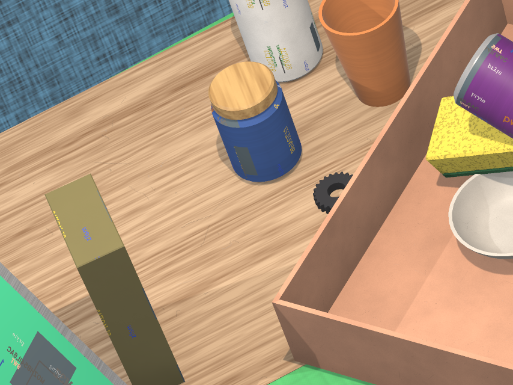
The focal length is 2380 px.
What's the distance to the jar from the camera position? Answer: 201 centimetres.
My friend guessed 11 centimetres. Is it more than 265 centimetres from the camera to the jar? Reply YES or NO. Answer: NO.
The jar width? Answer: 6 centimetres.
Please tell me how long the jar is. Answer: 11 centimetres.
